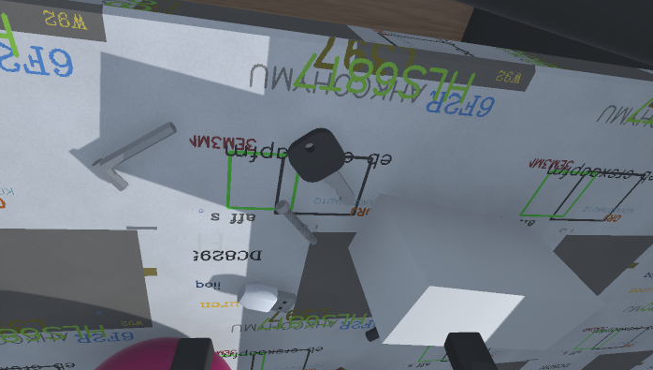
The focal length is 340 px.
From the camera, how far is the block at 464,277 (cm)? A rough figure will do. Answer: 13 centimetres.
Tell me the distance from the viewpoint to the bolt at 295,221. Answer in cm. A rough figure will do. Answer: 15 centimetres.
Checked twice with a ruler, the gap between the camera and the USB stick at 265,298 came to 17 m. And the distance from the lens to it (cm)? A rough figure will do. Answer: About 17 centimetres, going by the photo. Is 17 m a typo?
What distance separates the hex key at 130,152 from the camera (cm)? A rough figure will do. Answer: 12 centimetres.
